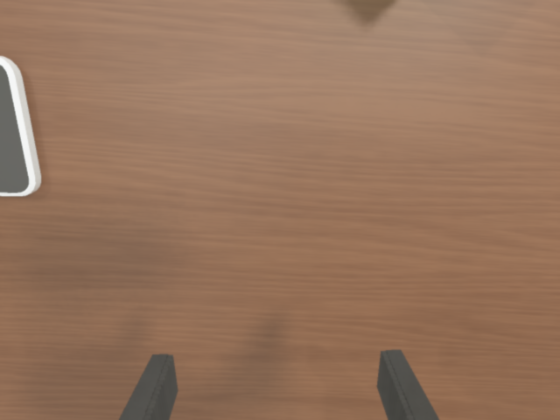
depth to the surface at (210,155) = 18.8 centimeters
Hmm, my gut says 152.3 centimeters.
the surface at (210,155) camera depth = 18.8 centimeters
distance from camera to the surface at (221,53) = 17.3 centimeters
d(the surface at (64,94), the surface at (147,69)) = 4.4 centimeters
